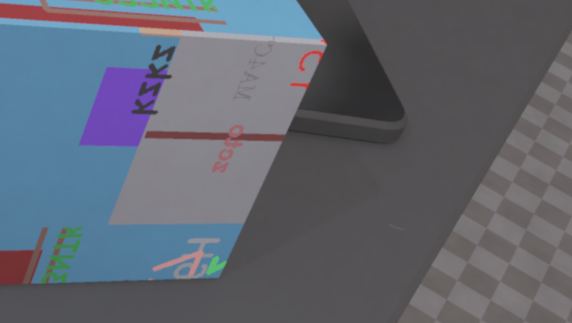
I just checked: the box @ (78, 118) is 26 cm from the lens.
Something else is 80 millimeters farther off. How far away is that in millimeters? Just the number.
340
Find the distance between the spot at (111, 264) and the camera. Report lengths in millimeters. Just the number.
292
